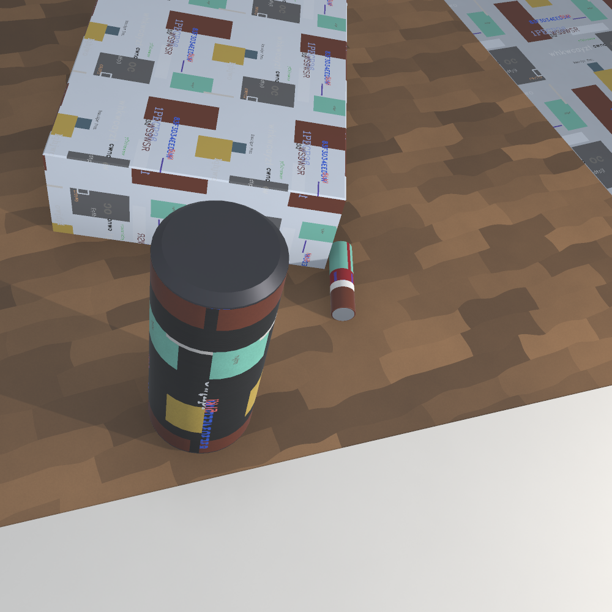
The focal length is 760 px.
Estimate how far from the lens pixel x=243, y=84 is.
454 millimetres
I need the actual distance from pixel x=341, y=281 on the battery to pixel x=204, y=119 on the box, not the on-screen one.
122 millimetres
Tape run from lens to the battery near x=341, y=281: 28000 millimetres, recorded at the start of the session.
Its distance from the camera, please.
It looks closer to 442 millimetres, so I'd double-check that 28000 millimetres.
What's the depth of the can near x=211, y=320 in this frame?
281 millimetres
